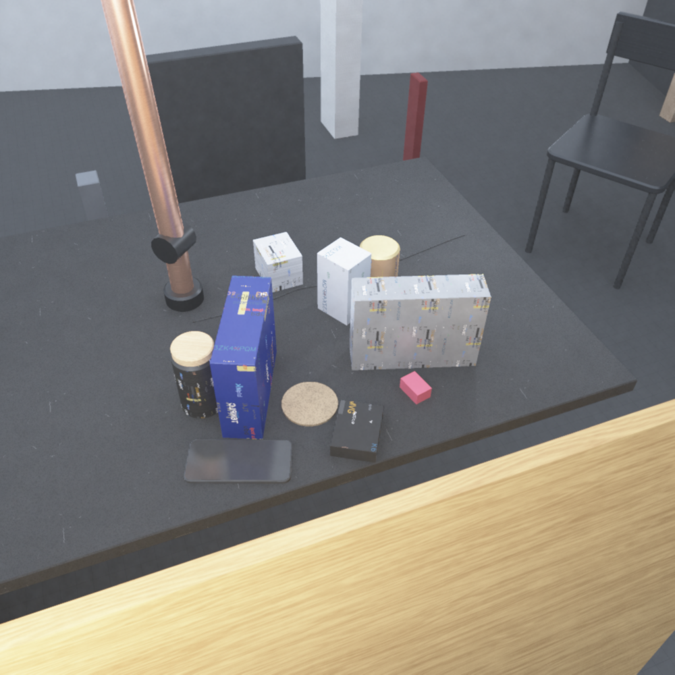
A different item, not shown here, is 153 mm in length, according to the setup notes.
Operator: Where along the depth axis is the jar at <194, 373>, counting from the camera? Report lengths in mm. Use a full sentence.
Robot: Relative to the camera, the jar at <194, 373> sits at a depth of 1006 mm.
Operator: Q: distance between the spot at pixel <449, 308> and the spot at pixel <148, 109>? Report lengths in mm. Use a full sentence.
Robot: As the crow flies, the spot at pixel <449, 308> to the spot at pixel <148, 109> is 555 mm.
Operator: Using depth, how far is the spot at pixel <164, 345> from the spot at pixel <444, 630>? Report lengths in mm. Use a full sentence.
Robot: Taking depth into account, the spot at pixel <164, 345> and the spot at pixel <444, 630> are 688 mm apart.
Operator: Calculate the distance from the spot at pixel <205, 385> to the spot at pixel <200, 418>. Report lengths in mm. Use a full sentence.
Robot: The direct distance between the spot at pixel <205, 385> and the spot at pixel <200, 418> works out to 74 mm.
